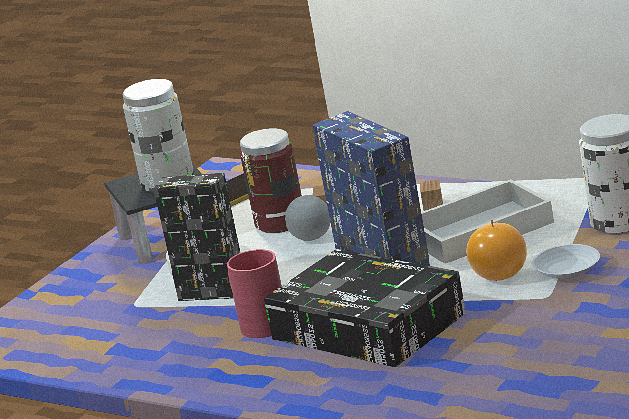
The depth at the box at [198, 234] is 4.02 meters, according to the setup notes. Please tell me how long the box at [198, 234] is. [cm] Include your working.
Distance ≈ 402.0 cm (given)
Endpoints: (187, 175), (213, 299)
Apparent span = √((213 - 187)² + (299 - 175)²) = 127 px
Focal length ≈ 2110 px
Actual span = distance × apparent span / focal length = 402.0 × 127 / 2110 = 24.2 cm
